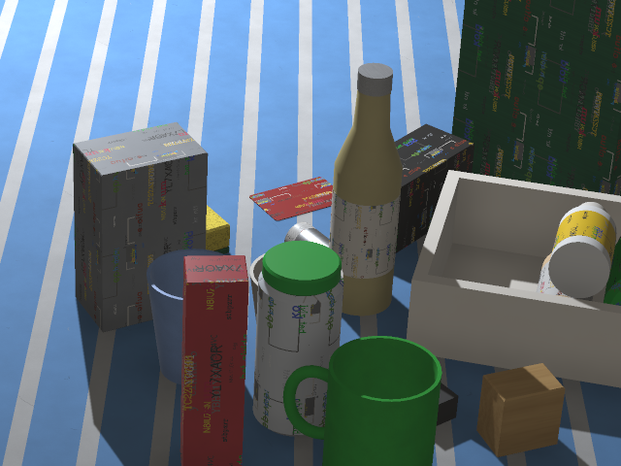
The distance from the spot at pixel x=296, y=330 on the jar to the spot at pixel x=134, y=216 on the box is 0.21 meters.
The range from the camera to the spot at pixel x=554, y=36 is 1.79 meters.
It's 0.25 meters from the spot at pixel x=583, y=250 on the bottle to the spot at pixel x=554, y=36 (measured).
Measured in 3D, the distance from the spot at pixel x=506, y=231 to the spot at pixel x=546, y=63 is 0.16 meters.
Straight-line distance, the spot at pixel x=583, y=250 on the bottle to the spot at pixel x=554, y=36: 0.25 meters.
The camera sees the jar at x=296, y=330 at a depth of 1.49 meters.
